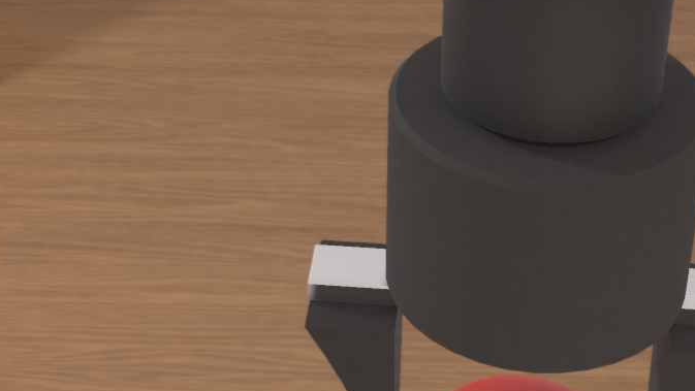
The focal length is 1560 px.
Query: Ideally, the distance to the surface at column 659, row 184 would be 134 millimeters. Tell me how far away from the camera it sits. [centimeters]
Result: 31.9 cm
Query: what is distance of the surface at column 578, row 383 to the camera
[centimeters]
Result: 210.1 cm
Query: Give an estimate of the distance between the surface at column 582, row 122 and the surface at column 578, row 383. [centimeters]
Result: 182.3 cm
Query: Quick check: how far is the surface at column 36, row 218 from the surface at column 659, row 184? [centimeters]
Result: 211.6 cm
